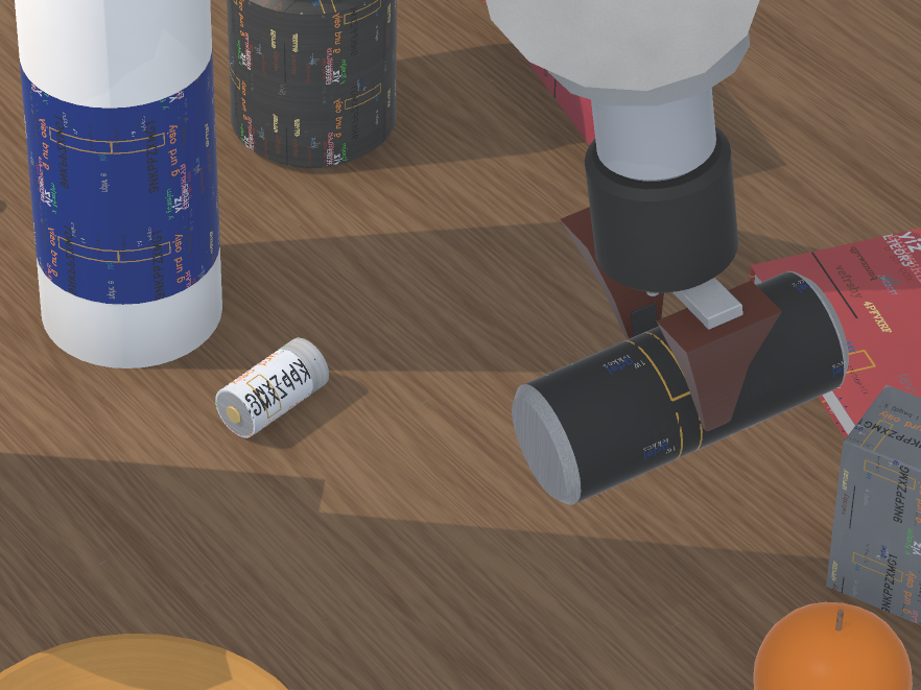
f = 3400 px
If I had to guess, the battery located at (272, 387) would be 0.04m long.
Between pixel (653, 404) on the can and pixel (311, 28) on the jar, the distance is 0.37m.
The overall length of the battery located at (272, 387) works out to 0.06m.
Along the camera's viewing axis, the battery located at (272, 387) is 1.57m out.
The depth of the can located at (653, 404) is 1.37m.
